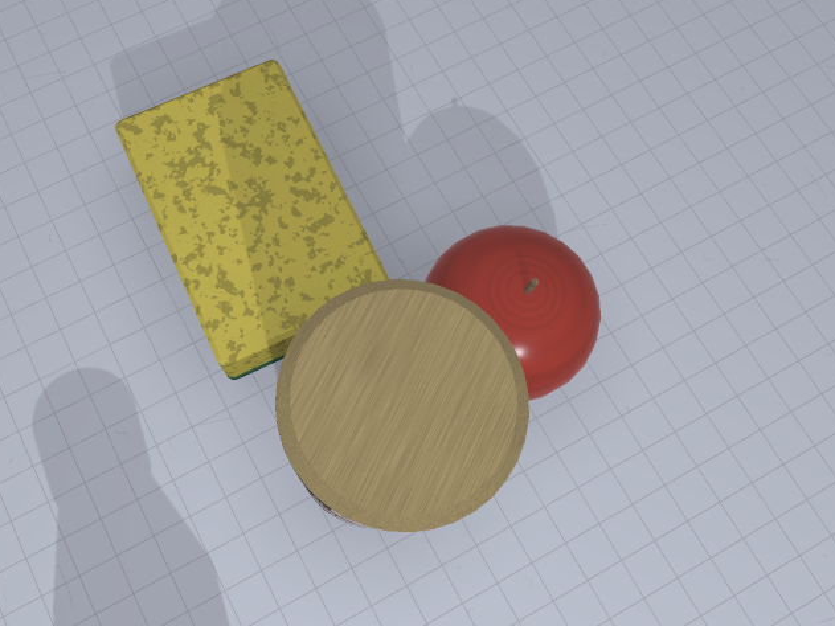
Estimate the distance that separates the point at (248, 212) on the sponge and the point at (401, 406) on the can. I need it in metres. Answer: 0.14 m
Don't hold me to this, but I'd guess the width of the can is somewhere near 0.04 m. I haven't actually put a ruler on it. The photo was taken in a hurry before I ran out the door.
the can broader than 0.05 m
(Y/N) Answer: Y
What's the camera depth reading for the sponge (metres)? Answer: 0.31 m
